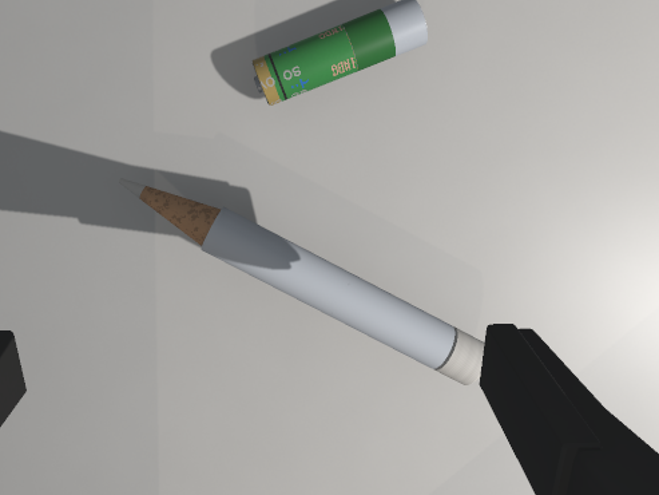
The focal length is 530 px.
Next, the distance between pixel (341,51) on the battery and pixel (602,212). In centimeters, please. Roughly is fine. 10 cm.
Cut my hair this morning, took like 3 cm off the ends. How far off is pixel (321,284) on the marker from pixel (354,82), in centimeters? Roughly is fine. 6 cm.
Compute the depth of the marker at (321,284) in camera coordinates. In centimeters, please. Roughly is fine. 16 cm.
